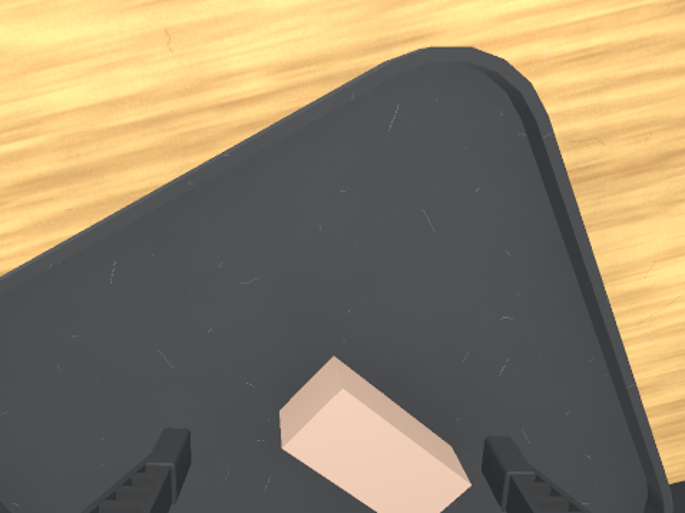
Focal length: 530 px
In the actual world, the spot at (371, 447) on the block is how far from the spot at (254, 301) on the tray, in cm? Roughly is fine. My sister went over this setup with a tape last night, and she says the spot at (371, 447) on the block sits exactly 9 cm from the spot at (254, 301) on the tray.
9 cm.
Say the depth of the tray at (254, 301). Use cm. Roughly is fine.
25 cm.
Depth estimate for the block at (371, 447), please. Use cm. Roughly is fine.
25 cm.
